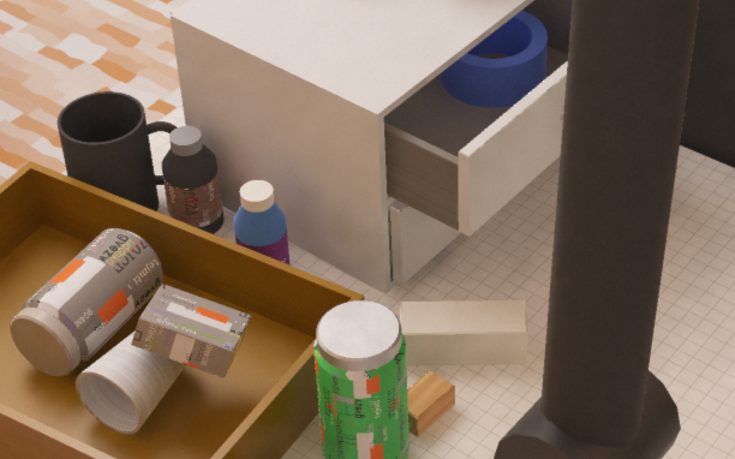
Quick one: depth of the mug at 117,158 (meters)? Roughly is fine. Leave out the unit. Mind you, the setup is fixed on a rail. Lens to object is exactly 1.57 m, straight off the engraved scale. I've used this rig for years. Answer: 1.57
